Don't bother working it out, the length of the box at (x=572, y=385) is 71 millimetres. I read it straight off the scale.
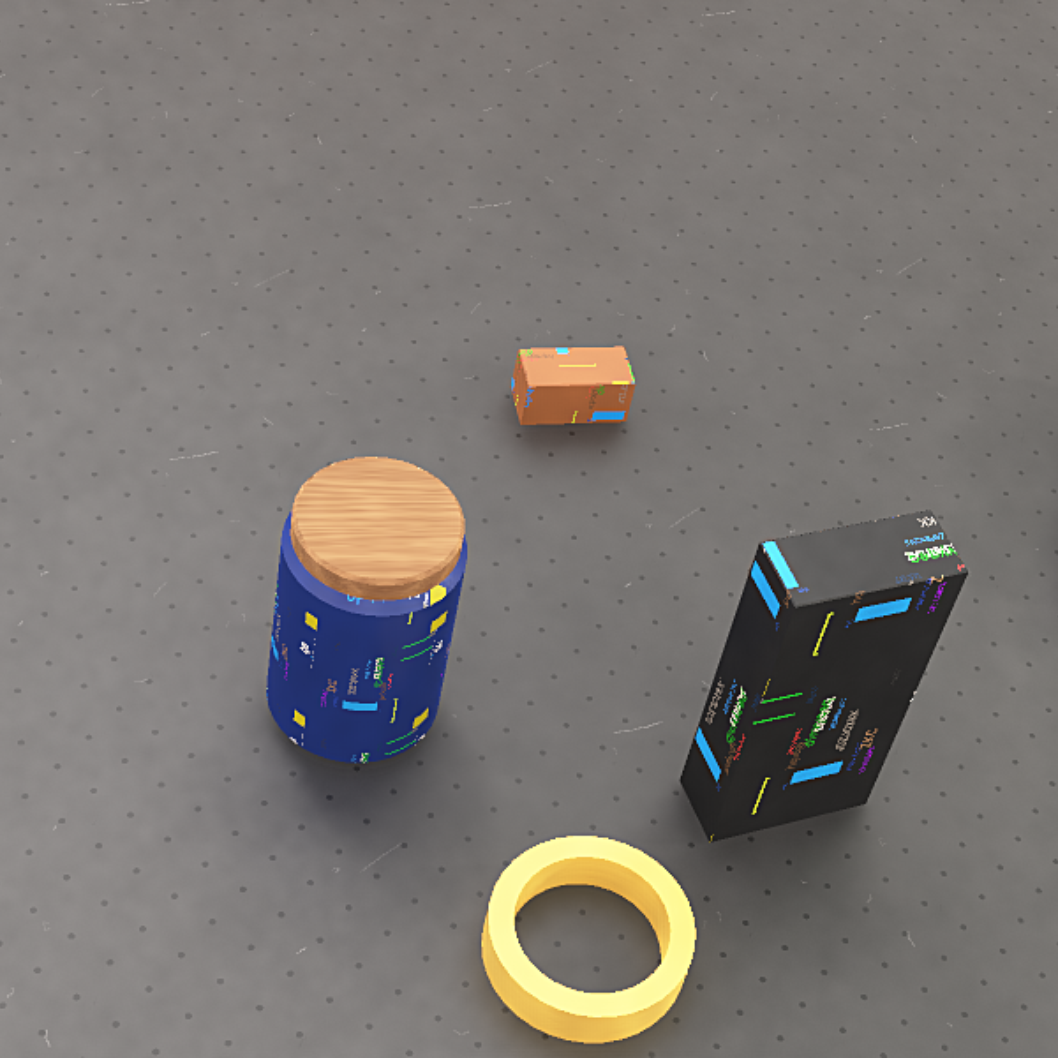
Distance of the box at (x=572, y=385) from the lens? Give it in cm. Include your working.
Actual span = 7.1 cm (as stated)
Edge pixels: (512, 386), (633, 386)
Apparent span = 633 - 512 = 121 px
Focal length: about 2250 px
Depth = focal length * actual span / apparent span = 2250 * 7.1 / 121 = 132.0 cm
